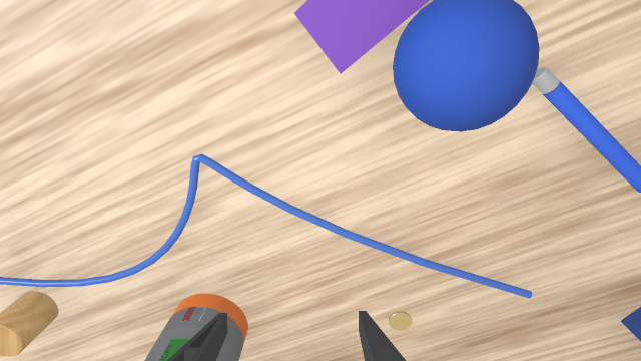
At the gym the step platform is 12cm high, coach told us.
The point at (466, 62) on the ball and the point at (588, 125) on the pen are 11.6cm apart.
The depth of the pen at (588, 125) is 20.5cm.
